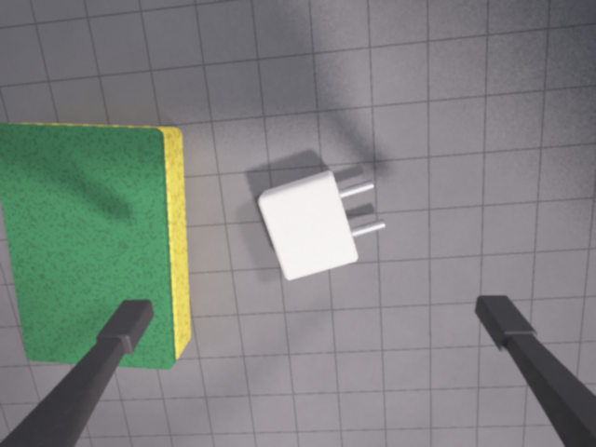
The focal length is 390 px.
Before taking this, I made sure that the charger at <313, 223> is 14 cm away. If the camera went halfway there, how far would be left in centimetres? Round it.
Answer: It works out to 7 cm.
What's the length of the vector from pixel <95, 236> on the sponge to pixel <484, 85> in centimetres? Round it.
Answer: Straight line: 15 cm.
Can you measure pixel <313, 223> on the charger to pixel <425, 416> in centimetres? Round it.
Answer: It comes to 11 cm.
